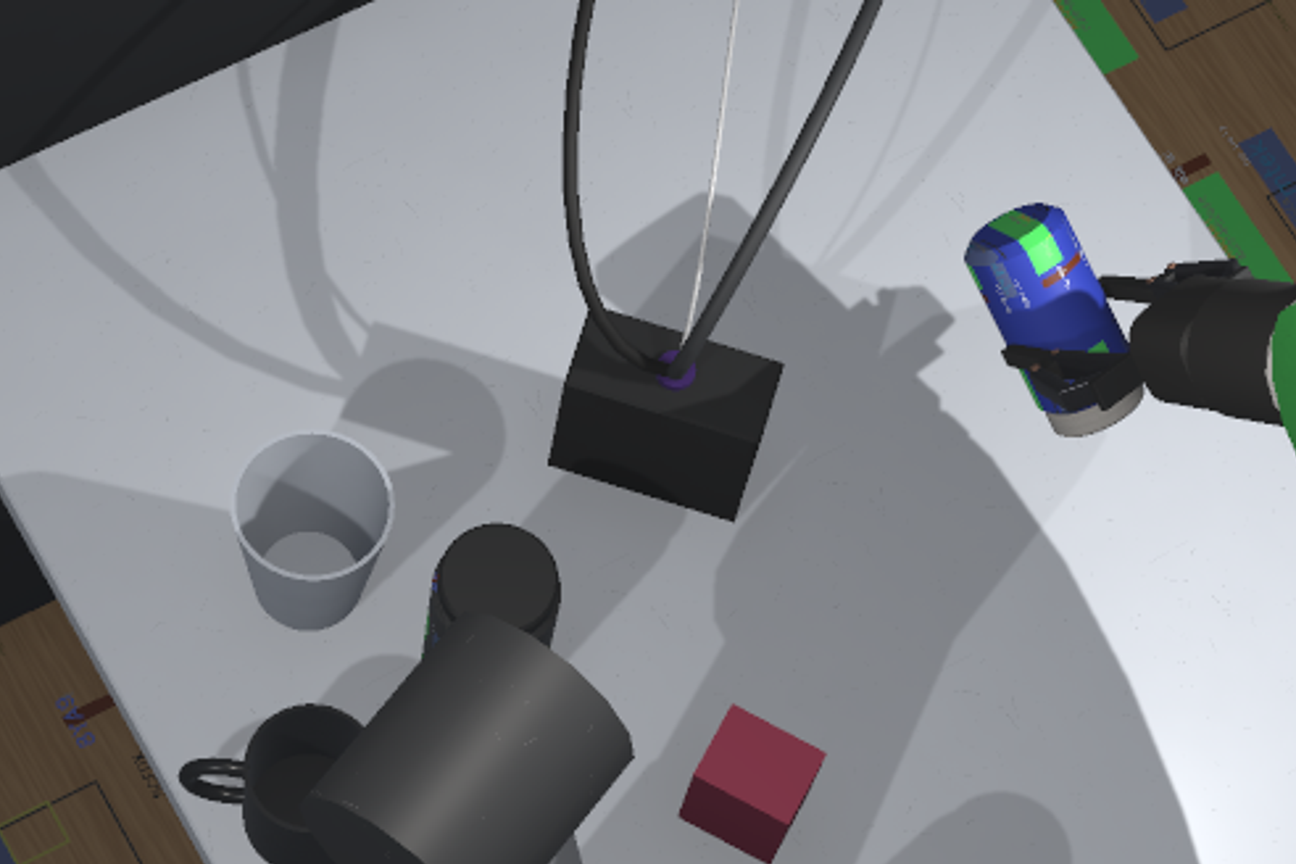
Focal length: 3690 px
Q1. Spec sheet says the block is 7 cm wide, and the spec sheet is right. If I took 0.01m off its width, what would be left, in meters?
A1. 0.06m

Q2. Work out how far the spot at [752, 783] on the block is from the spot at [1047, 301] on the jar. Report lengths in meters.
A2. around 0.36m

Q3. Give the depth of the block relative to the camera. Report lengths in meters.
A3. around 2.4m

